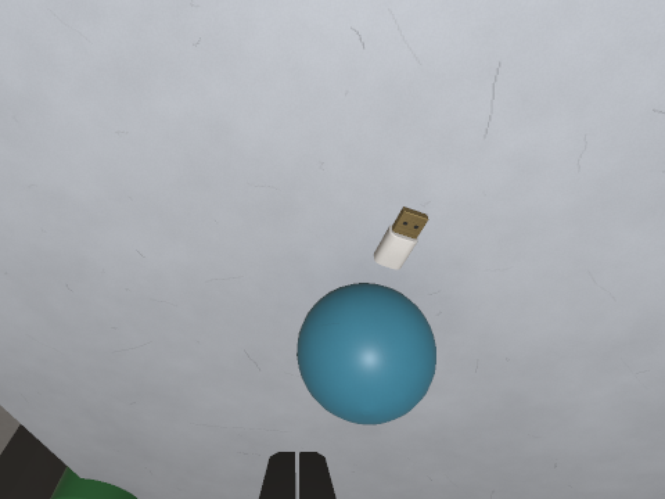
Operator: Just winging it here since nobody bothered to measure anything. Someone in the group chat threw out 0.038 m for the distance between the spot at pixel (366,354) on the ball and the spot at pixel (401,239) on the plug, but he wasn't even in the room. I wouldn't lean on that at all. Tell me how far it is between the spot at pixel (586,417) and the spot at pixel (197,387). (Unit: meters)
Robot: 0.257 m.
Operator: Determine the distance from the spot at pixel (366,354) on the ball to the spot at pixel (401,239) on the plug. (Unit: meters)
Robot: 0.055 m.
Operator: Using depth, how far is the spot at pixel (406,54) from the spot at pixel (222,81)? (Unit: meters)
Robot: 0.072 m.
